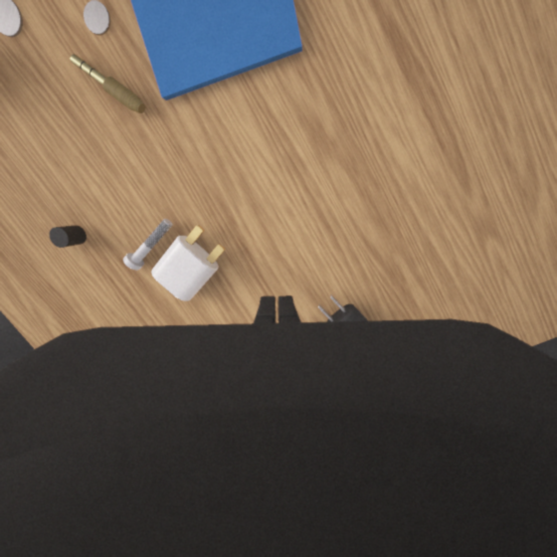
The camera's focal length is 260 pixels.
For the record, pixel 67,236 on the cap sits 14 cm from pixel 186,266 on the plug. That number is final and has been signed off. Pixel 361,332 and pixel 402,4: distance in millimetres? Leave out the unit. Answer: 302
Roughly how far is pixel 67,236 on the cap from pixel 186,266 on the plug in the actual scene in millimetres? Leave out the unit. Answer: 140
